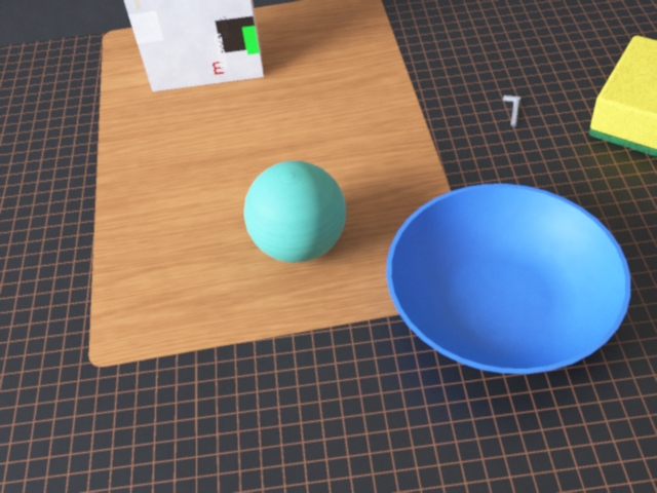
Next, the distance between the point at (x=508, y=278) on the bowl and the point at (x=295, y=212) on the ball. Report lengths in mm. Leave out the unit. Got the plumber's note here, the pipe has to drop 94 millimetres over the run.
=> 148
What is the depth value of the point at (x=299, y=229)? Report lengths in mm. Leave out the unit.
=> 501
